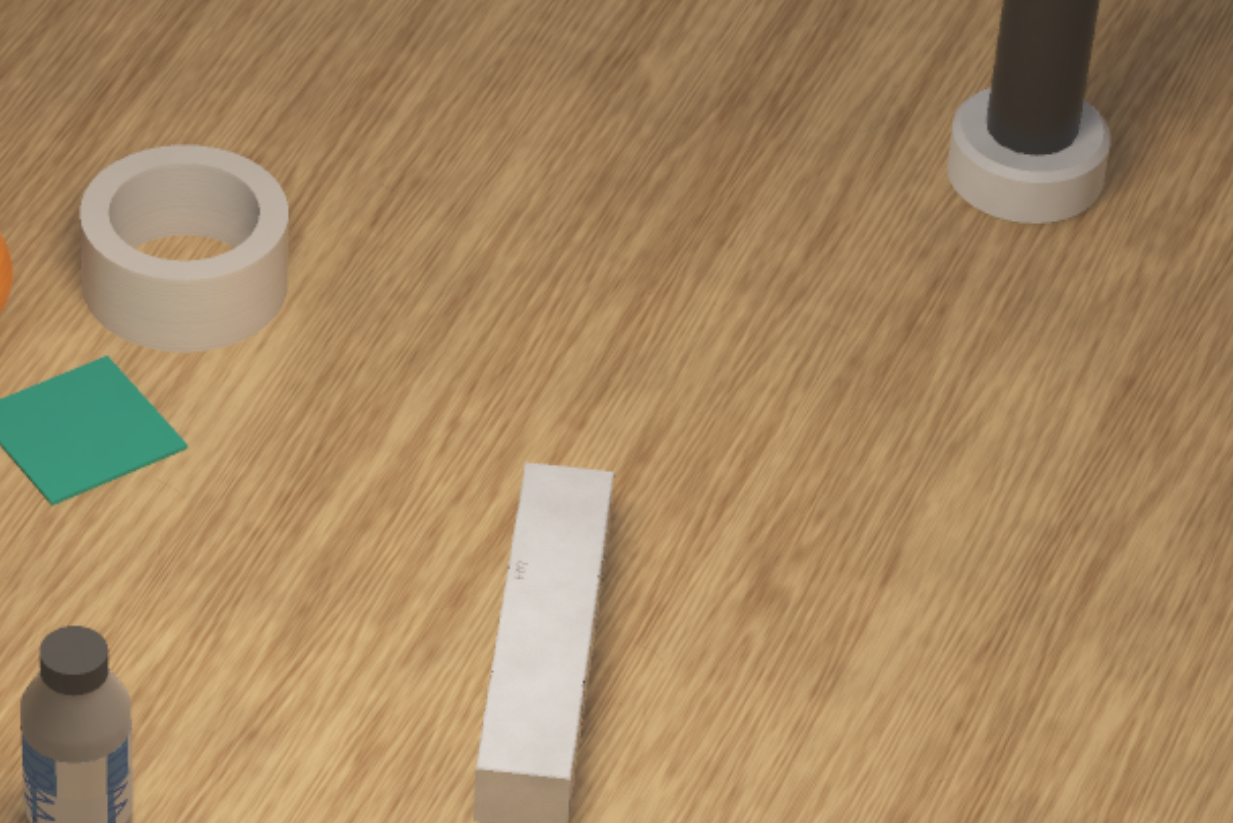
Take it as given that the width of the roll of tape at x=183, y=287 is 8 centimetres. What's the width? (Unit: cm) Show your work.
True span: about 8.0 cm (given)
No estimate is needed, so the answer is 8.0 cm.
